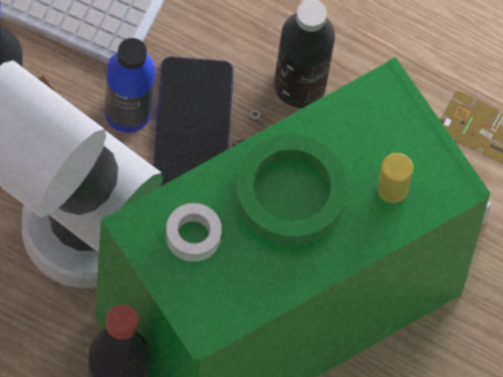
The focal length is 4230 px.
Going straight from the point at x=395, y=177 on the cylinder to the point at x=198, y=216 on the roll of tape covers 0.2 m.
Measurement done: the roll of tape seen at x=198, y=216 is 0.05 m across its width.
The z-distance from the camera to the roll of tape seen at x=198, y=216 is 3.93 m.
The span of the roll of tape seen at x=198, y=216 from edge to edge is 0.05 m.
